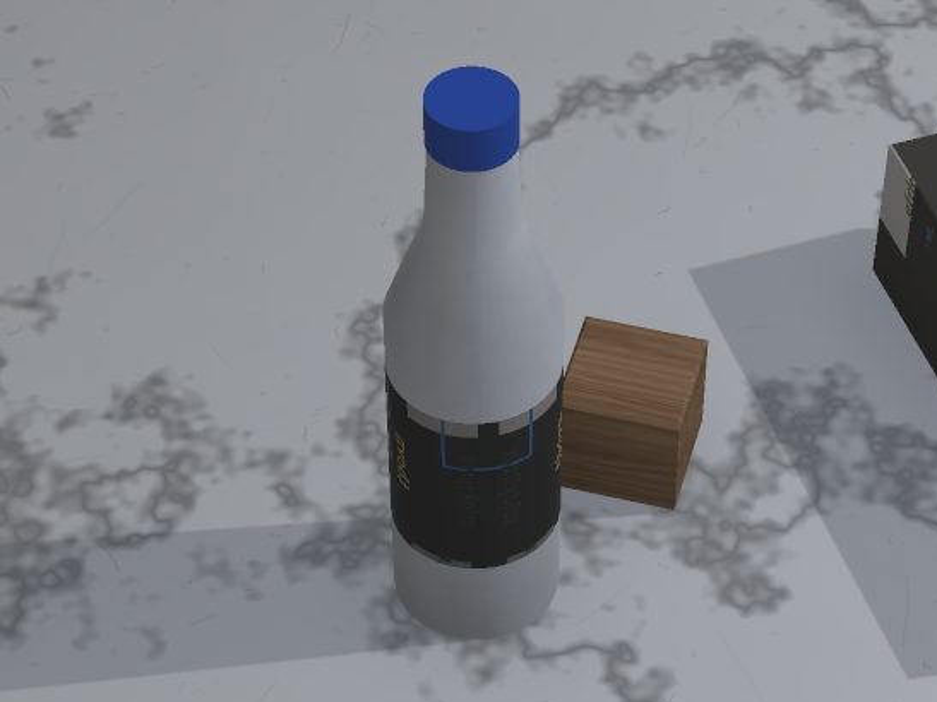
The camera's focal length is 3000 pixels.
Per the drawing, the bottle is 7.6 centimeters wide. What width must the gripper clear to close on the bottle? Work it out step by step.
Actual size = 7.6 cm (from the question)
Answer: 7.6 cm
